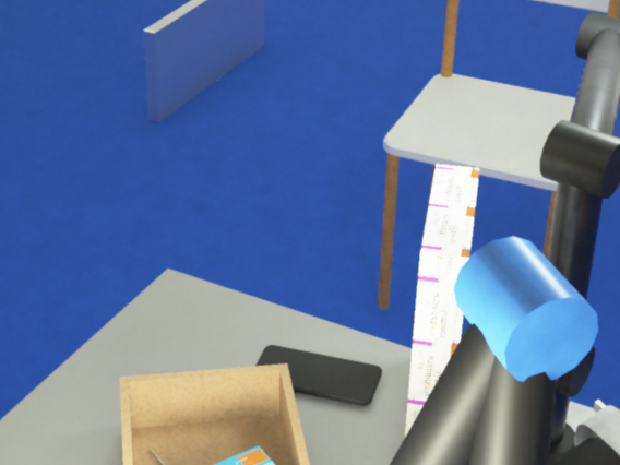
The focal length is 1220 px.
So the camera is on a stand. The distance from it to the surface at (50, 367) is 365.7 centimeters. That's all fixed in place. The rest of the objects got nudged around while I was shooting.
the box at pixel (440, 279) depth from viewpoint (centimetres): 171.7
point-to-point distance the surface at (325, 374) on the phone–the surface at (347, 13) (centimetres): 413.8
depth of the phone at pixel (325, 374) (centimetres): 205.2
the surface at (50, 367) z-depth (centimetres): 365.7
